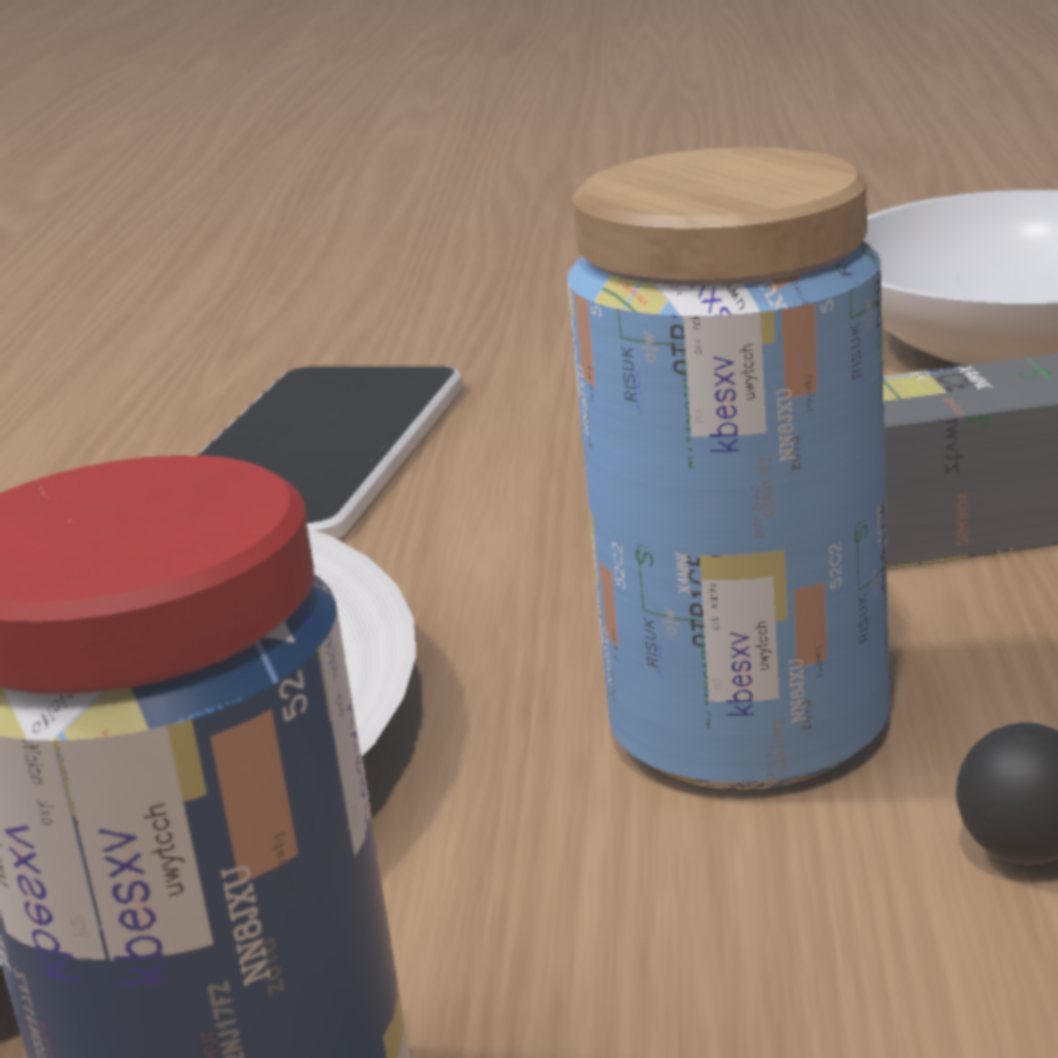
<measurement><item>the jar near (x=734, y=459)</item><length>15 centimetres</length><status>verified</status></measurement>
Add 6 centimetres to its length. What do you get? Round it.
21 centimetres
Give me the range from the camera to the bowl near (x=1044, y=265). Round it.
76 centimetres
